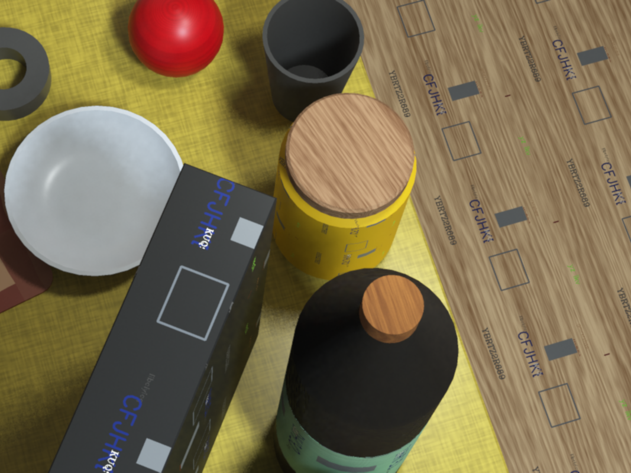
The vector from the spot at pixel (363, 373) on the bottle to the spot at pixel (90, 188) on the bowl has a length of 14.3 in.
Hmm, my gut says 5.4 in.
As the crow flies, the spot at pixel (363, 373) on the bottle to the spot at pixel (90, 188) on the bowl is 14.3 in.
